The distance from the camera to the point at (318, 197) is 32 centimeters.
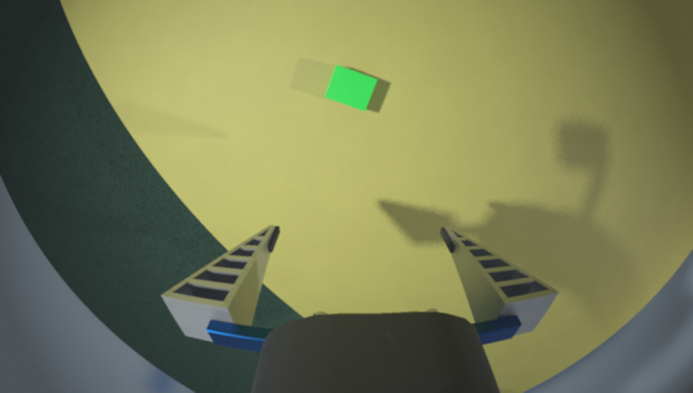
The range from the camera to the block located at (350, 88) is 24 centimeters.
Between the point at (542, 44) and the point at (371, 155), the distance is 26.7 centimeters.
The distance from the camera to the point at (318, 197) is 32 centimeters.
